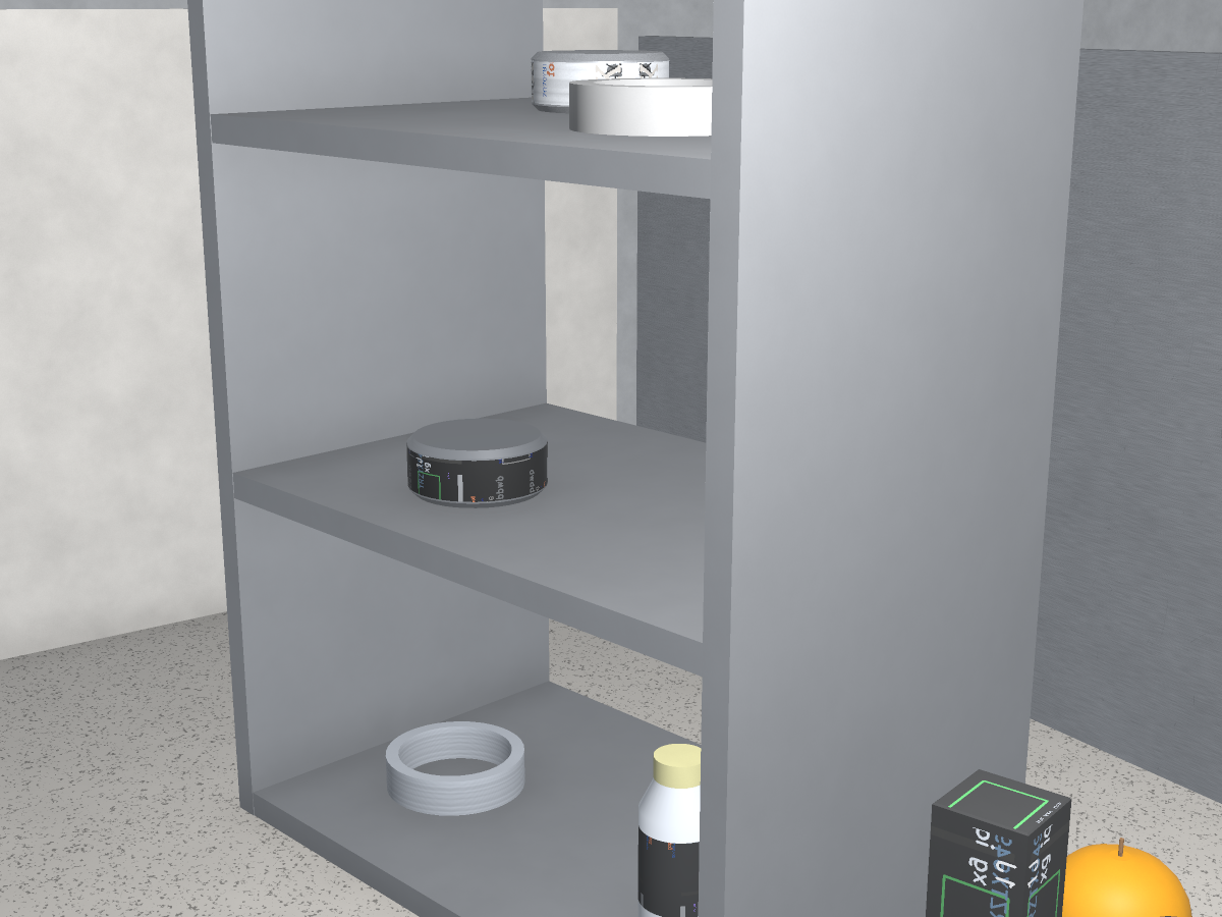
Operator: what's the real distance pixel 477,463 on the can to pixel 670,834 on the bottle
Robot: Around 23.8 cm, point to point.
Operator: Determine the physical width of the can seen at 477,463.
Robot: It's about 8.3 cm across.
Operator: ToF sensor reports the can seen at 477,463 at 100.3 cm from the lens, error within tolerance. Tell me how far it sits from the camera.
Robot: It's 100.3 cm.
